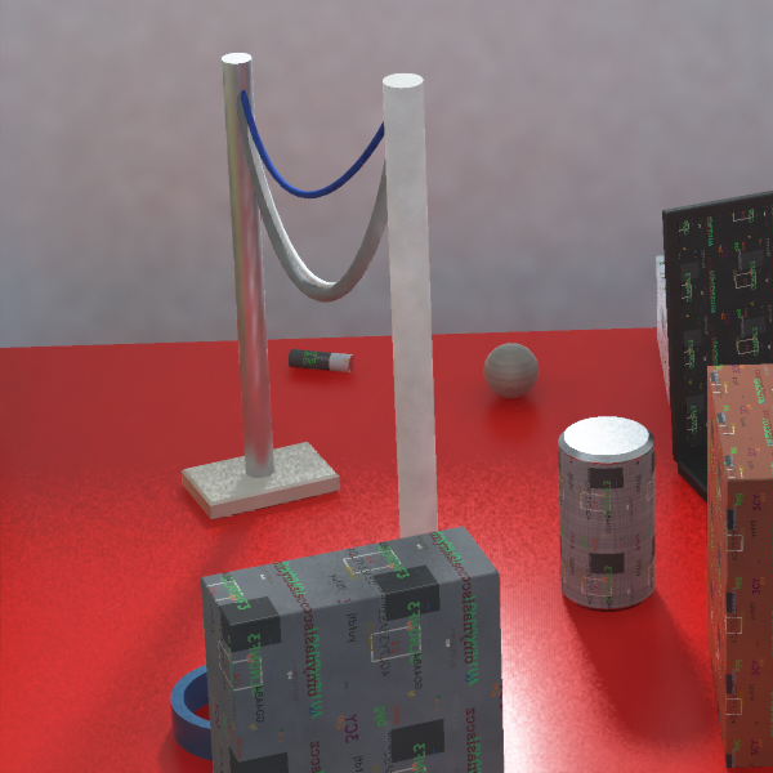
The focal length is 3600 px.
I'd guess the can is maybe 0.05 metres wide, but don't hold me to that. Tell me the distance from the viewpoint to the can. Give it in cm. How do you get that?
Physical size ≈ 6.4 cm
Opposite edges: (559, 514), (653, 513)
Apparent size = √((653 − 559)² + (514 − 513)²) = 94 px
Distance = focal length × physical size ÷ apparent size = 3600 × 6.4 ÷ 94 = 245.1 cm
